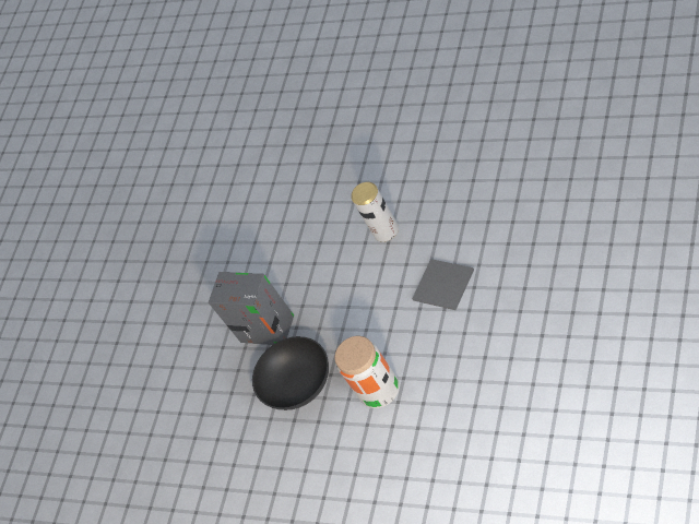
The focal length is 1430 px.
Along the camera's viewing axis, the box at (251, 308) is 2.61 m out.
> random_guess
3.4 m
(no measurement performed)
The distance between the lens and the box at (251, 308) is 2.61 m.
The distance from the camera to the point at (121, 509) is 2.64 m.
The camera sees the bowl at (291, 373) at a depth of 2.67 m.
